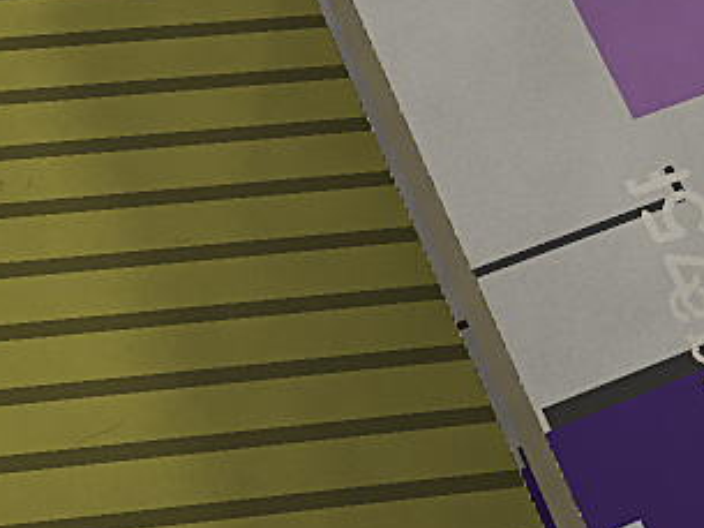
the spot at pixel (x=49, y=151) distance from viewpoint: 26.7cm
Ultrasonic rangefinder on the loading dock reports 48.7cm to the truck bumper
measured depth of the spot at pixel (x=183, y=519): 24.4cm
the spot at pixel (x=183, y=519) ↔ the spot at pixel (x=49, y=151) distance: 7.7cm
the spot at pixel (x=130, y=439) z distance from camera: 24.8cm
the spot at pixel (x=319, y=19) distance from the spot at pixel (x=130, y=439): 9.4cm
